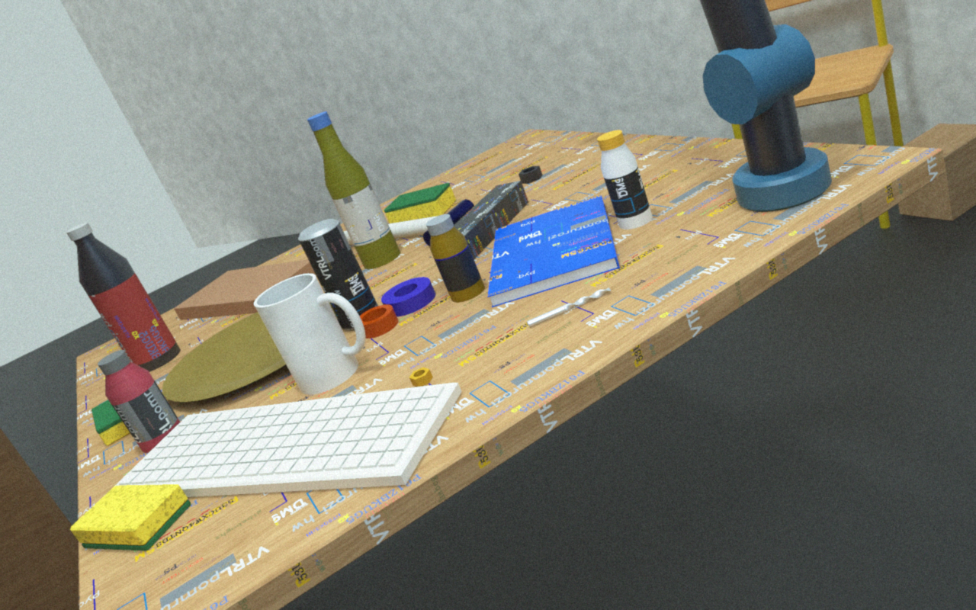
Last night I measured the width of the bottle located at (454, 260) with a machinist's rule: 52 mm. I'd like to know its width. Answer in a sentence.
Width-wise, the bottle located at (454, 260) comes in at 52 mm.
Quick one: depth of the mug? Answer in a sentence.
The distance from the camera to the mug is 1023 mm.
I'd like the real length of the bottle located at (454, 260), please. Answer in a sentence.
The overall length of the bottle located at (454, 260) works out to 128 mm.
